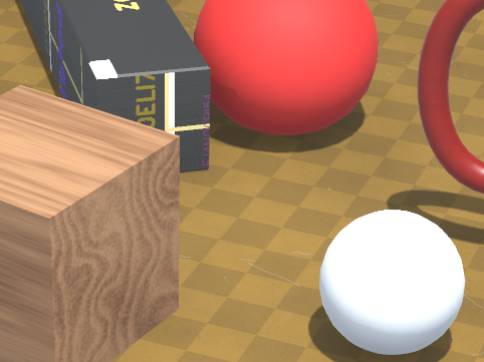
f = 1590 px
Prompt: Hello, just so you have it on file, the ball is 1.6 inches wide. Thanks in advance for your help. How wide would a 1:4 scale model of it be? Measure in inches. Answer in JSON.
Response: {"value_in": 0.4}

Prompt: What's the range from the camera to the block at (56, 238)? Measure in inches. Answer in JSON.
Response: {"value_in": 16.2}

